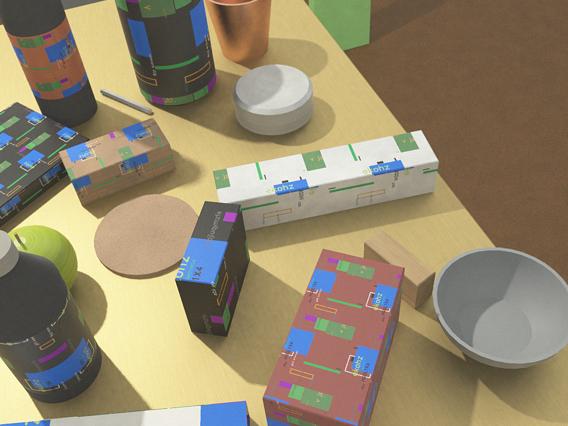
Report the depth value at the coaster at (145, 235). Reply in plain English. It's roughly 0.589 m from the lens.
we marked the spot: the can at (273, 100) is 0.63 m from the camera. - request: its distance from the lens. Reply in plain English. Depth: 0.63 m.
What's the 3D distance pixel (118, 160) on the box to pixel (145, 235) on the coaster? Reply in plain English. 0.077 m
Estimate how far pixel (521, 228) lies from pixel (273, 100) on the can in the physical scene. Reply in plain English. It comes to 1.163 m.
